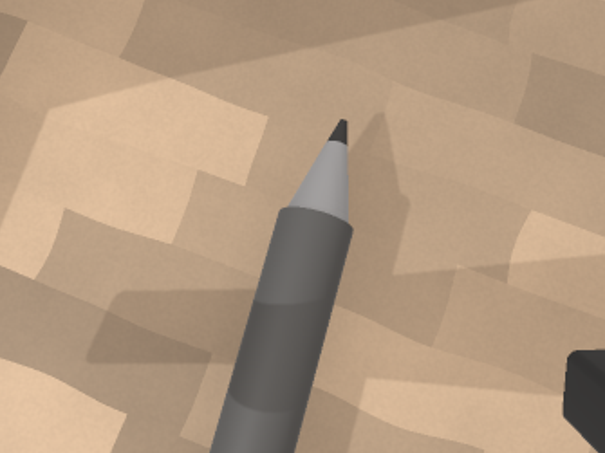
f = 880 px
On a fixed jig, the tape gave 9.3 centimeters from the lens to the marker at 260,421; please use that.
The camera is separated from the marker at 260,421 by 9.3 centimeters.
